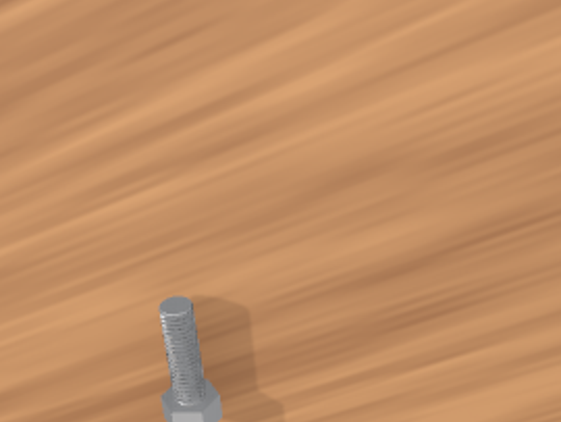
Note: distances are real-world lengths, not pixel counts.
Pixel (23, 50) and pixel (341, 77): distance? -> Close to 1.9 inches.
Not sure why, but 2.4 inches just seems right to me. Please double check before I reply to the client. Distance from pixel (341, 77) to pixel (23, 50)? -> Around 1.9 inches, point to point.
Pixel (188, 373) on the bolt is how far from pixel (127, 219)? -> Looks like 1.1 inches.
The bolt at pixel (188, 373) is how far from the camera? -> Around 6.2 inches.
